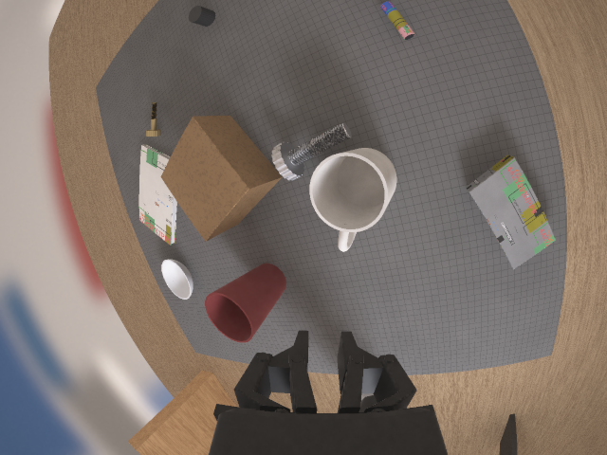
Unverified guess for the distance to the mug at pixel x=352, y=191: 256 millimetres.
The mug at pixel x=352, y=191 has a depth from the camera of 317 millimetres.
